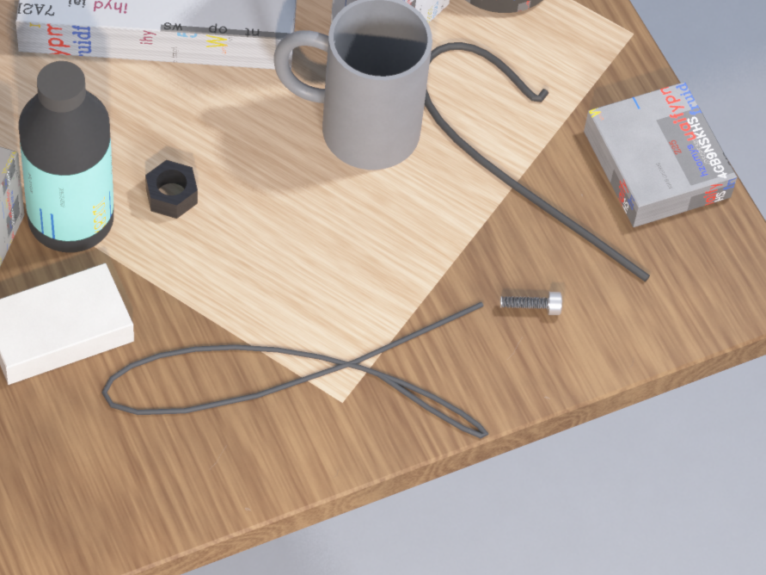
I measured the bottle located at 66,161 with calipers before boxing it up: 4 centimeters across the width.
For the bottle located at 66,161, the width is 4 centimeters.
